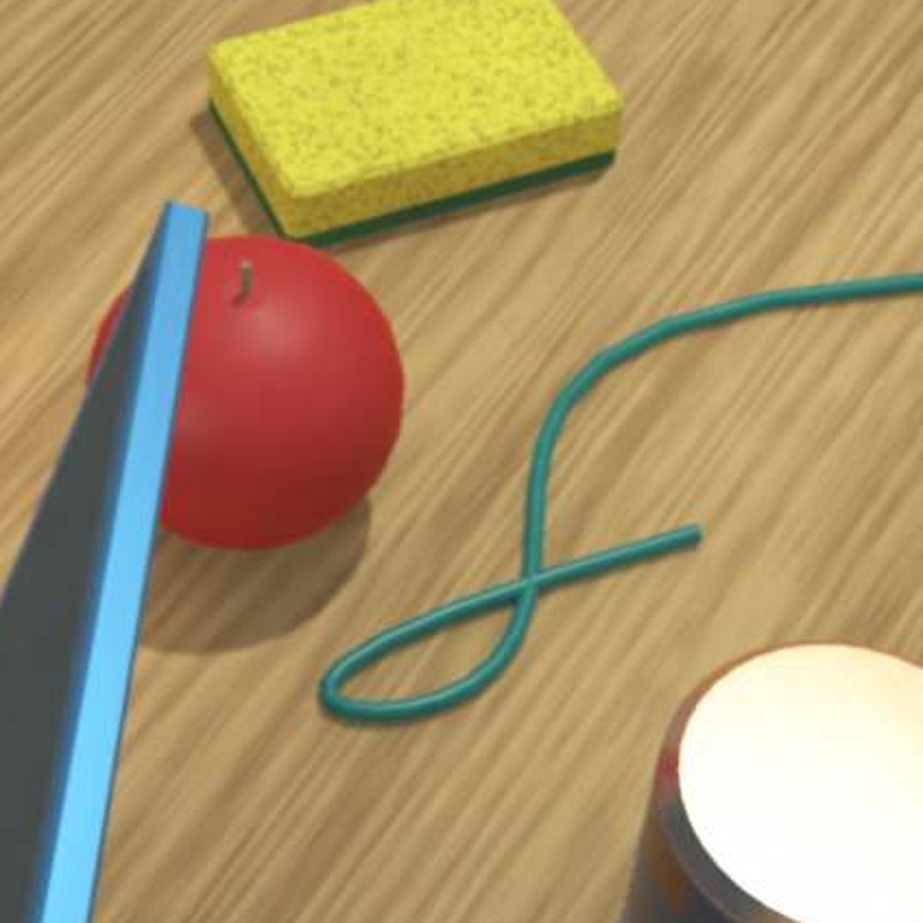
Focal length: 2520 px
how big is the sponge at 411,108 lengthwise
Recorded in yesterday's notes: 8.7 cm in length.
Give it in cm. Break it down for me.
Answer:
Physical size ≈ 8.7 cm (from the question)
There's nothing to calculate: the length is 8.7 cm.
